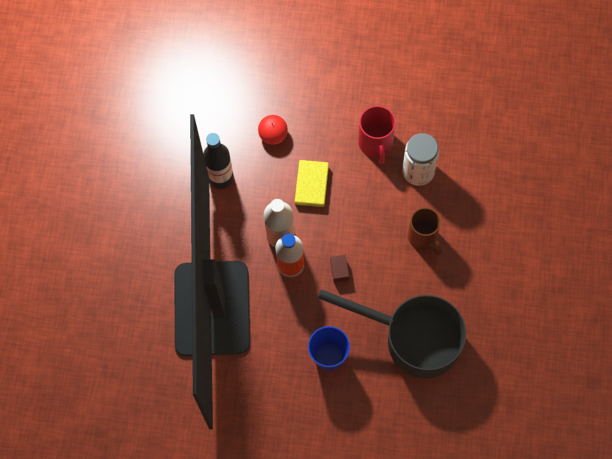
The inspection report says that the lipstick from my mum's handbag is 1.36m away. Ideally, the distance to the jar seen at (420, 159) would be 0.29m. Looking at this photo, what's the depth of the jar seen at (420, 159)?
2.94m
